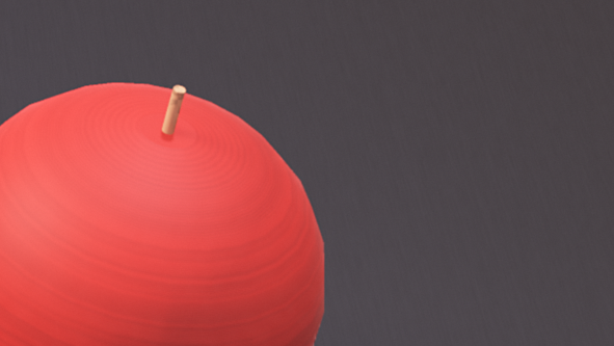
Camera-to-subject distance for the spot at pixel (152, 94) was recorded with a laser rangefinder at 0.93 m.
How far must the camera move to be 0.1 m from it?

0.83 m

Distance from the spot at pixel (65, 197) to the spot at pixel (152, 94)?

0.052 m

